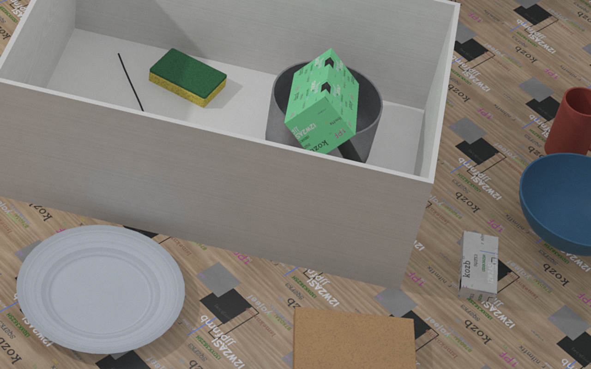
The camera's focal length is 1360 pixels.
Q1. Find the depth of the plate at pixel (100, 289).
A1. 1.85 meters, roughly.

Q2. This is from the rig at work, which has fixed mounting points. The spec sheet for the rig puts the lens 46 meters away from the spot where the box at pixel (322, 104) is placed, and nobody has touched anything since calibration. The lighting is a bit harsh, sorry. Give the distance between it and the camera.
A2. It looks closer to 1.87 meters, so I'd double-check that 46 meters.

